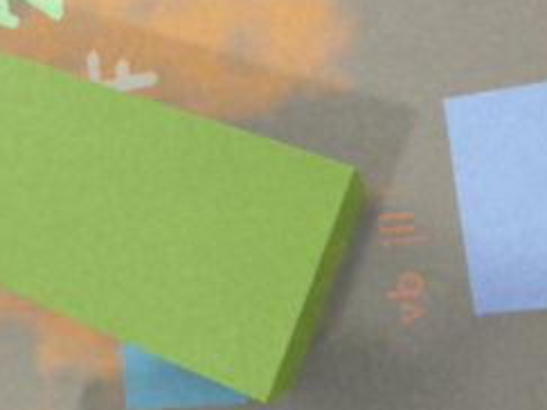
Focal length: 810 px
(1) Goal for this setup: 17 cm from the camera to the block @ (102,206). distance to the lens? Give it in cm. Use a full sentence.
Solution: The distance from the camera to the block @ (102,206) is 14.4 cm.
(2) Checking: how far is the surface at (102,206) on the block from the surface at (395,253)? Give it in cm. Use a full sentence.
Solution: In the real scene, the surface at (102,206) on the block and the surface at (395,253) are separated by 5.7 cm, point to point.
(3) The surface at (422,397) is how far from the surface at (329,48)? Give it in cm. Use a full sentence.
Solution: The straight-line distance between the surface at (329,48) and the surface at (422,397) is 7.1 cm.
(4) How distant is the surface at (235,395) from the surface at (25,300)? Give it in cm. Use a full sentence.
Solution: As the crow flies, the surface at (25,300) to the surface at (235,395) is 5.1 cm.
